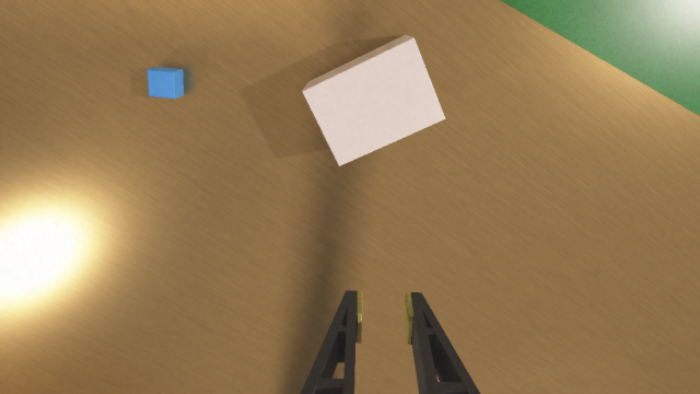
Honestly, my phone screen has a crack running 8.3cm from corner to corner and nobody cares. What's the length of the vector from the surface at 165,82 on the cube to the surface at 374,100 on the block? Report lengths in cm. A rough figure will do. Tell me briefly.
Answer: Estimated: 15cm.
